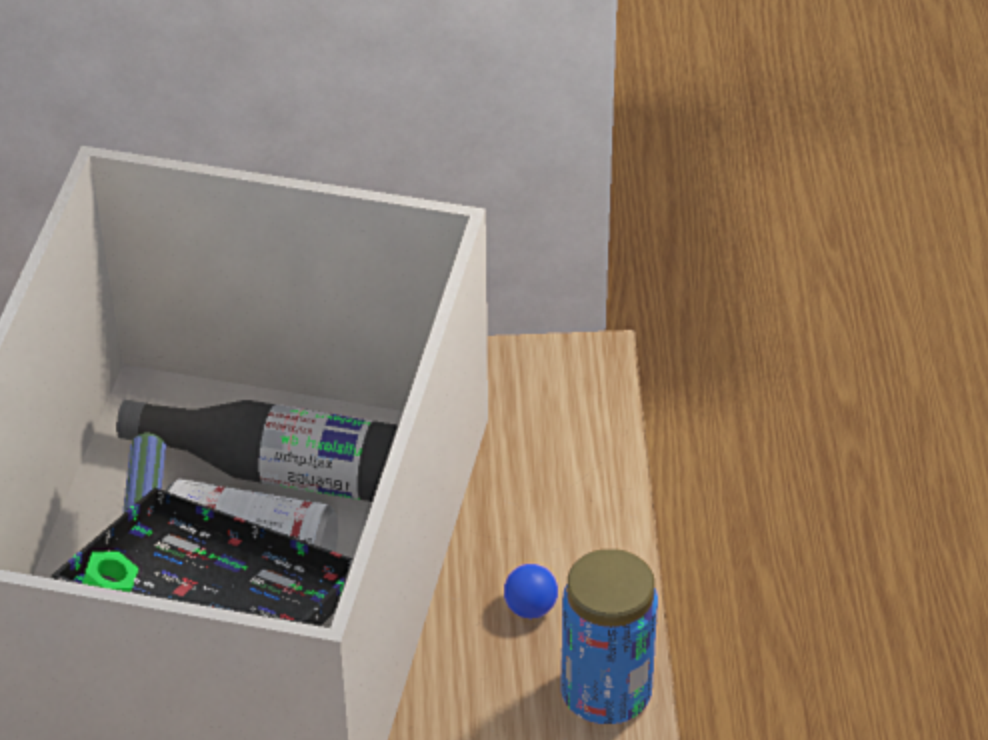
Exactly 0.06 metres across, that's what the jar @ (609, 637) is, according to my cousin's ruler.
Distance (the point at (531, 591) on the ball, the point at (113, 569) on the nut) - 0.29 metres.
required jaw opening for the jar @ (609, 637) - 0.06 metres.
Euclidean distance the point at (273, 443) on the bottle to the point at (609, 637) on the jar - 0.32 metres.
